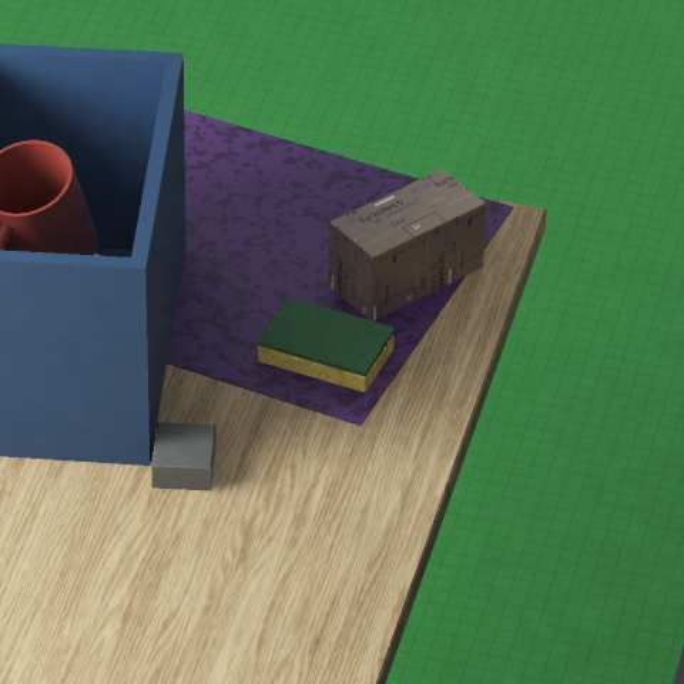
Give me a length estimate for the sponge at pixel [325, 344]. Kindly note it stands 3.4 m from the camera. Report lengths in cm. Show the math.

Depth = 340.0 cm, as given
Edges: (266, 327), (385, 361)
Span in pixels = sqrt((385 - 266)^2 + (361 - 327)^2) = 124 px
Focal length ≈ 3900 px
Physical span = depth * span in pixels / focal length = 340.0 * 124 / 3900 = 10.8 cm
